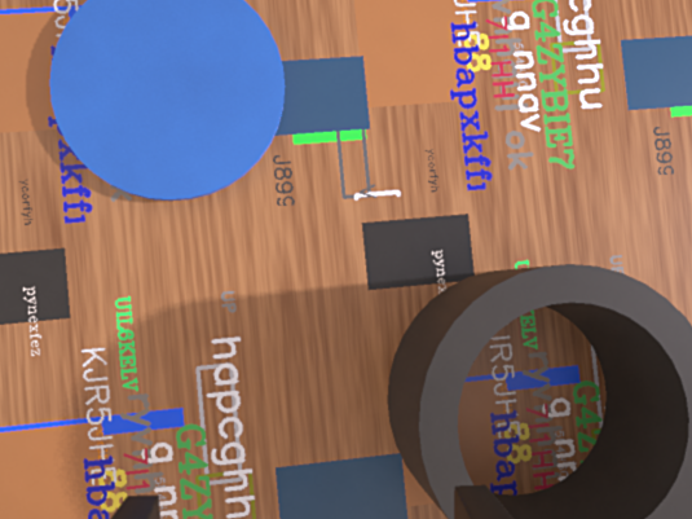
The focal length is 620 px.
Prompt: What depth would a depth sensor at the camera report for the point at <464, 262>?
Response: 24.7 centimetres

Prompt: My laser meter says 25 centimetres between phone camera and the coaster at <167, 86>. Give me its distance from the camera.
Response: 25 centimetres

